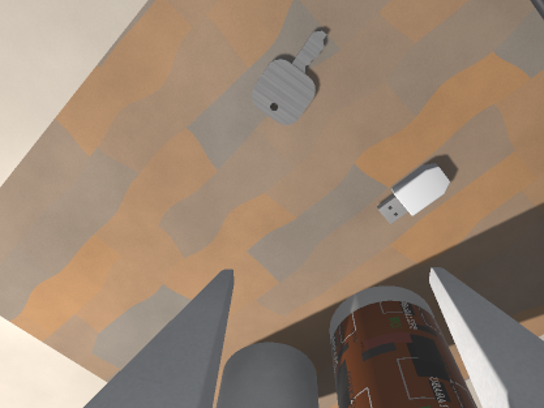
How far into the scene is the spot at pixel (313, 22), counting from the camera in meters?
0.195 m
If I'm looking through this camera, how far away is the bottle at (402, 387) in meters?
0.183 m
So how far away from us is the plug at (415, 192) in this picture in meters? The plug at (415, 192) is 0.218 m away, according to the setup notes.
0.218 m
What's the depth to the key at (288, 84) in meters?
0.204 m
